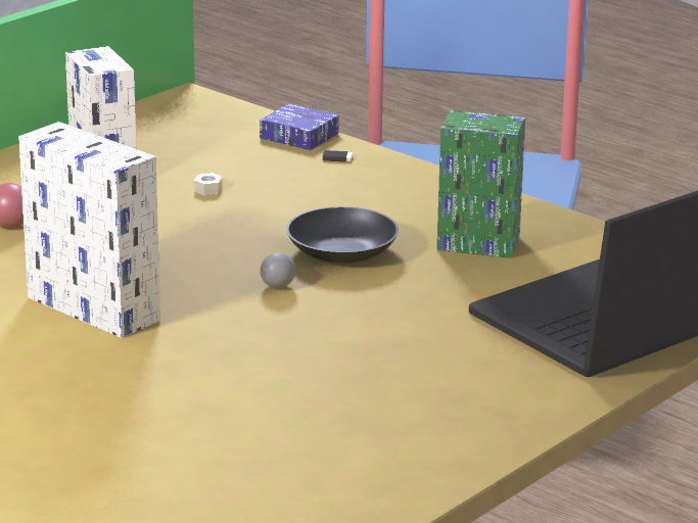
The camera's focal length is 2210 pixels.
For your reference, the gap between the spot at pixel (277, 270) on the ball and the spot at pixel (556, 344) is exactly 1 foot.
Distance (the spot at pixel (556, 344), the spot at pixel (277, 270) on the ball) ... 1 foot
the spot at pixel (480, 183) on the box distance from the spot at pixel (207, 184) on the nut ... 1 foot
